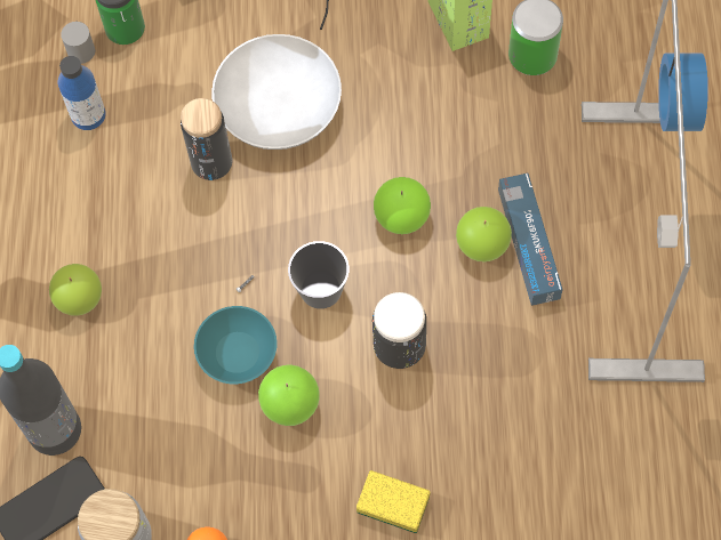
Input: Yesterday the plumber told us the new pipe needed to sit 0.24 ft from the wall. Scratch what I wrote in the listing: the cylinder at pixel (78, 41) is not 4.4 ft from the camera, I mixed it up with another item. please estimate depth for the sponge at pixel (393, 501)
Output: 7.6 ft
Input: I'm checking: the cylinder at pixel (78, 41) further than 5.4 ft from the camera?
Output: Yes
